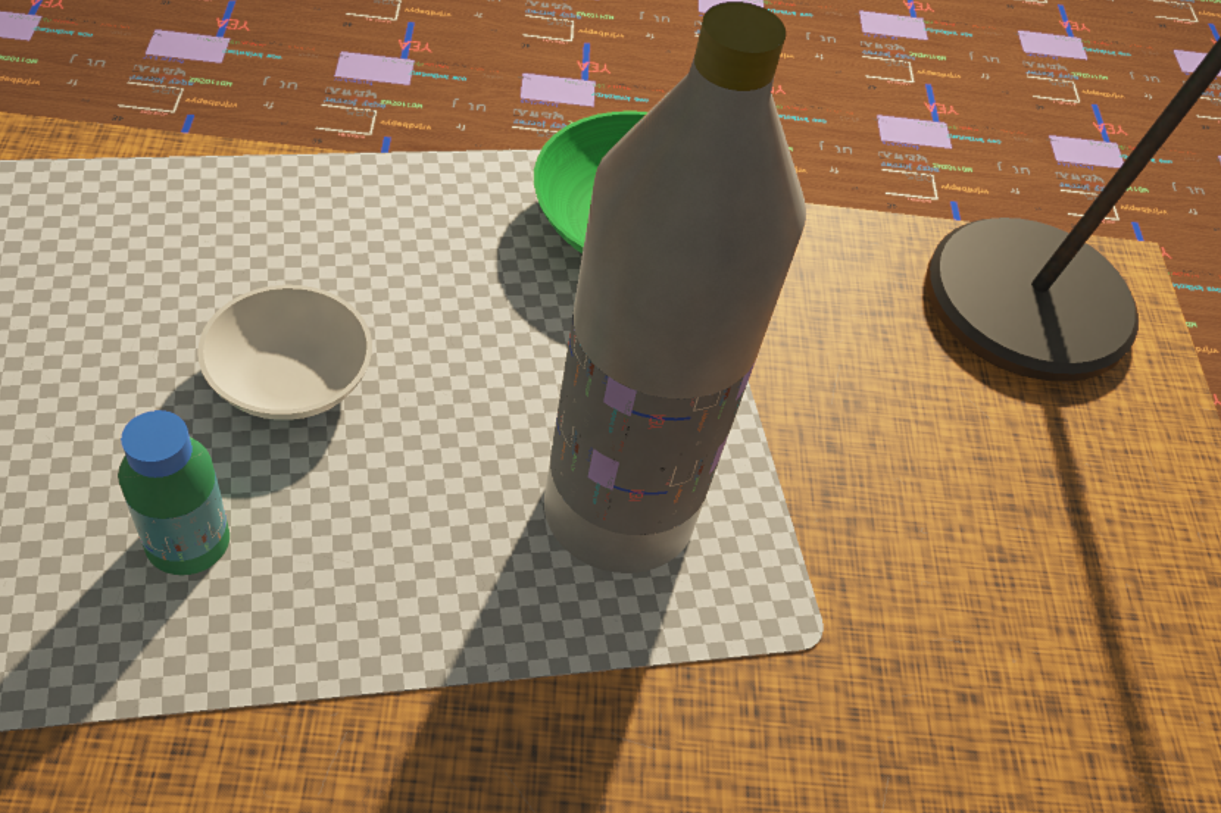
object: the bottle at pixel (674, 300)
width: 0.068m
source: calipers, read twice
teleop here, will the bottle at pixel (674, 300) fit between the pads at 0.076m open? Yep.
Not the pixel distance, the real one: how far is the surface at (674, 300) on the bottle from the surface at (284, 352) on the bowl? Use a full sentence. Going straight from the surface at (674, 300) on the bottle to the surface at (284, 352) on the bowl covers 0.256m.
